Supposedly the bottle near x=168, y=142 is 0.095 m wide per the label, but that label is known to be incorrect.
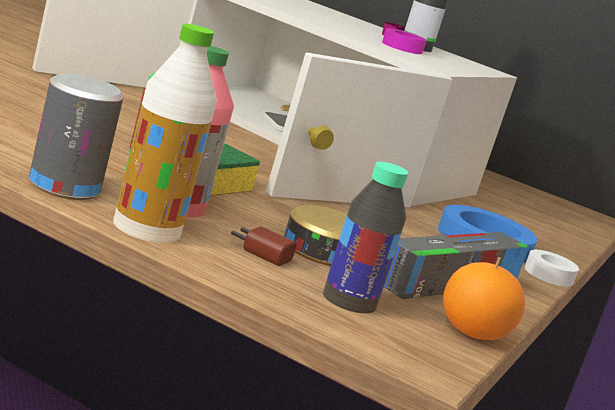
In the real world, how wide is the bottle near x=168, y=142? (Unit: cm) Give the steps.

Distance from the camera ≈ 98.5 cm
Endpoints: (136, 124), (205, 141)
Size in the image = √((205 − 136)² + (141 − 124)²) = 71 px
Focal length ≈ 1060 px
True size = distance from the camera × size in the image ÷ focal length = 98.5 × 71 ÷ 1060 = 6.6 cm
